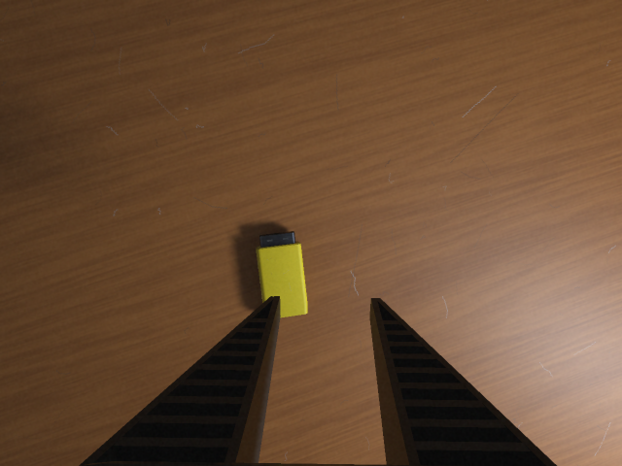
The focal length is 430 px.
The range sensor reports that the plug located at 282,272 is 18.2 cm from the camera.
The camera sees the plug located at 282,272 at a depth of 18.2 cm.
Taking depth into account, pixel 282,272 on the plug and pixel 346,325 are 4 cm apart.
